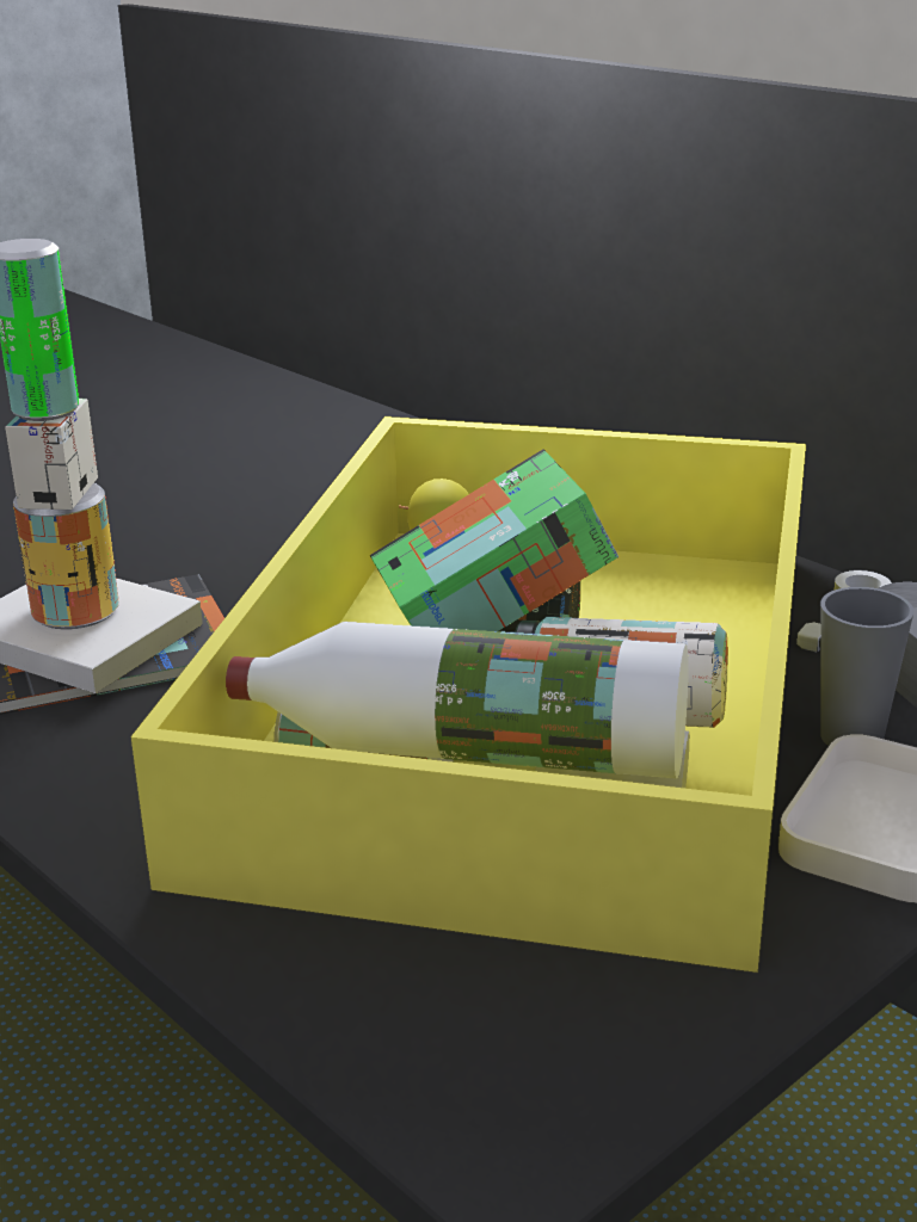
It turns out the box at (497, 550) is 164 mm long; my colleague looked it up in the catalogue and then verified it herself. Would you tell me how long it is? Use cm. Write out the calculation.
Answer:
Real size ≈ 16.4 cm (from the question)
No estimate is needed, so the answer is 16.4 cm.
